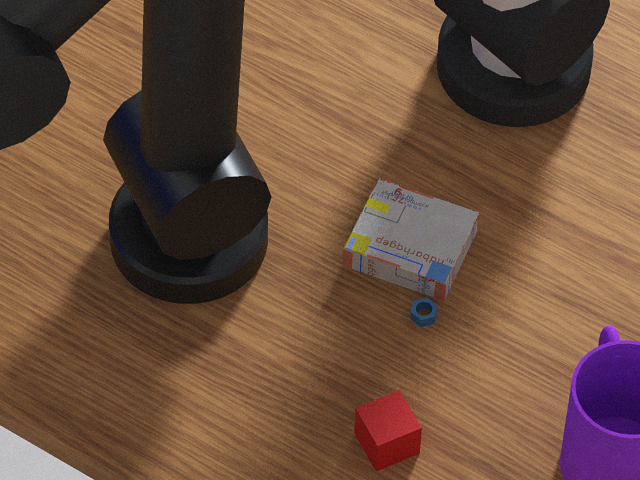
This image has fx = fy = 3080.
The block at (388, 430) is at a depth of 2.33 m.
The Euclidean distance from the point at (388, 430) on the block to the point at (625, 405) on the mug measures 0.19 m.
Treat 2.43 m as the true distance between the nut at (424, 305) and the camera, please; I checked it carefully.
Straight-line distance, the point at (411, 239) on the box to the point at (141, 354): 0.23 m.
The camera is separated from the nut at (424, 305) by 2.43 m.
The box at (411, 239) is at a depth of 2.44 m.
